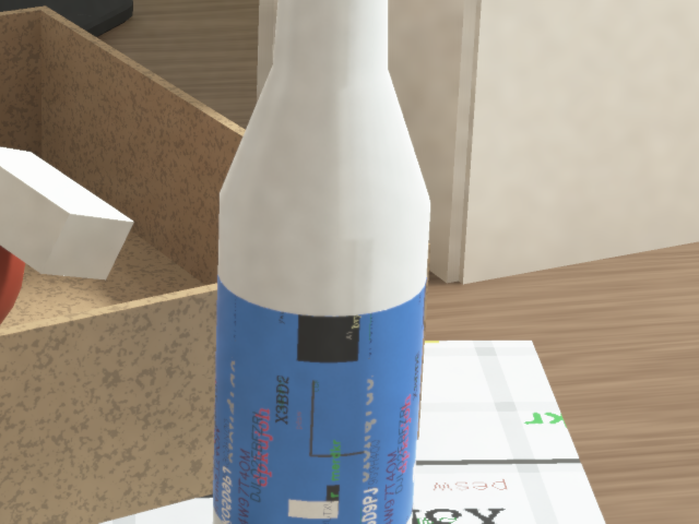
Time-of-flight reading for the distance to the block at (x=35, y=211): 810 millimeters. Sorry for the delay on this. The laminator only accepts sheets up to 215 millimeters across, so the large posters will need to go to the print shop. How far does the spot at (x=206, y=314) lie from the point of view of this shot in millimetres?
roughly 771 millimeters

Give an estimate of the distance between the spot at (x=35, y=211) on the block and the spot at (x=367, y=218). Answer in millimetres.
roughly 194 millimeters

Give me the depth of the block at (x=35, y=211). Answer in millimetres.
810 millimeters

